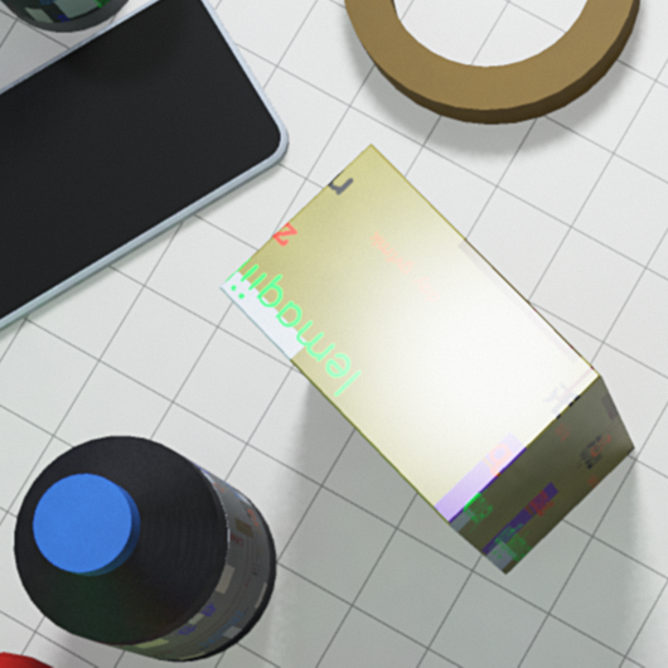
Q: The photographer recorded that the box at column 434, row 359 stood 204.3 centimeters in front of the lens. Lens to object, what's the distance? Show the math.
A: Distance from the camera ≈ 204.3 cm (your figure)
So the depth is 204.3 cm.
